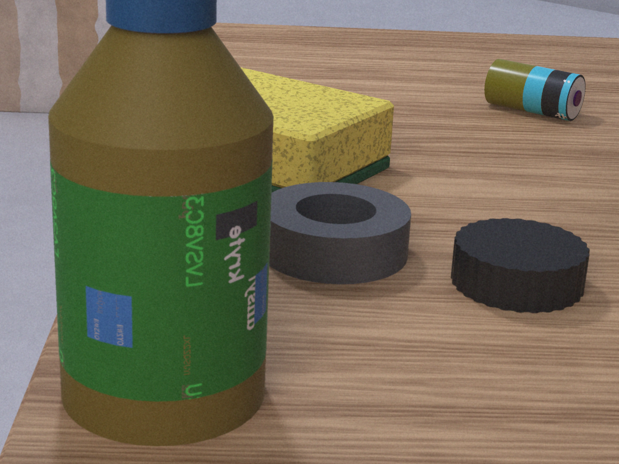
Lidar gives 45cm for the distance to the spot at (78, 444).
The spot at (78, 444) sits 45cm from the camera.
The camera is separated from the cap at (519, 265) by 56.8cm.
